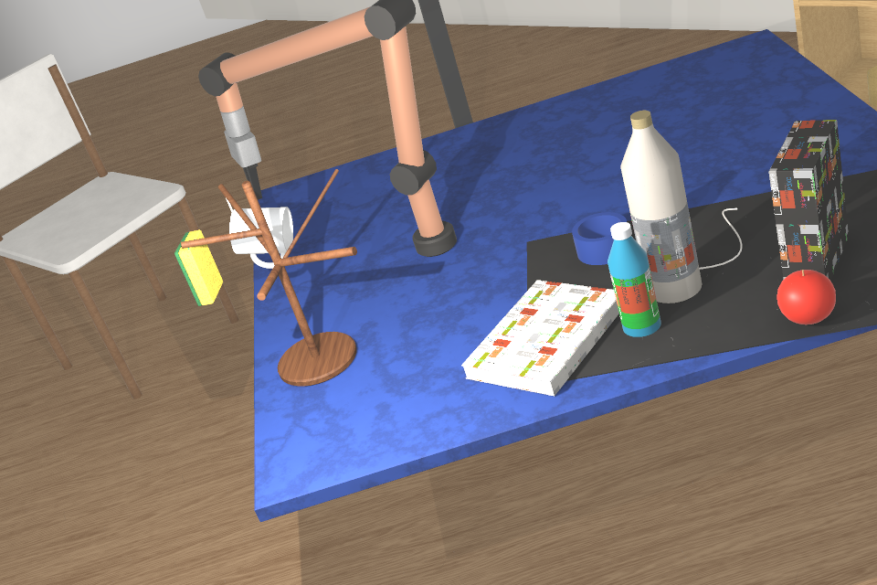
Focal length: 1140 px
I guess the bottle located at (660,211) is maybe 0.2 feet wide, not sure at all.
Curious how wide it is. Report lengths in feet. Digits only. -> 0.3
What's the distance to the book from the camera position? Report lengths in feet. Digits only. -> 5.9
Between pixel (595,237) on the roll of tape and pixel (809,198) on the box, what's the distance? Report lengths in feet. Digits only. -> 1.5
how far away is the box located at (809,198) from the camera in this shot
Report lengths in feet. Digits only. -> 5.4
